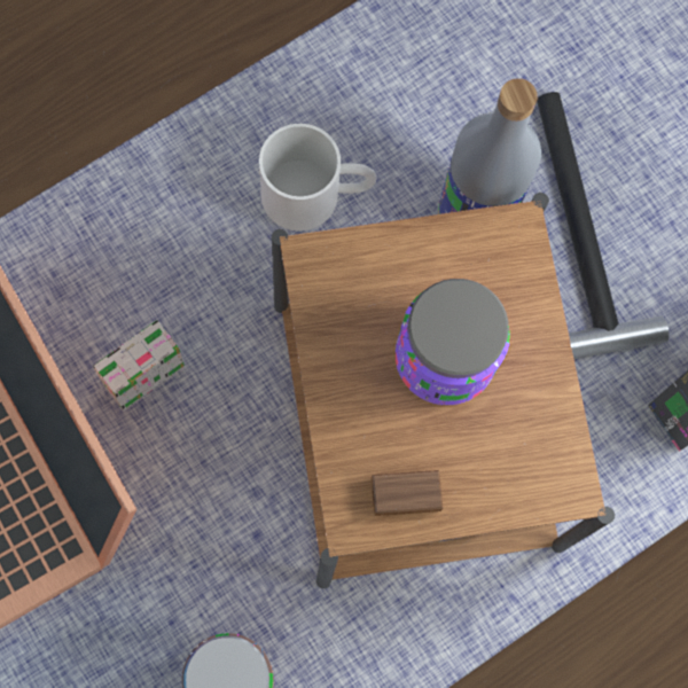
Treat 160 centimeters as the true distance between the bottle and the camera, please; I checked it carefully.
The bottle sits 160 centimeters from the camera.
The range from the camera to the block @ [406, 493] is 149.7 centimeters.
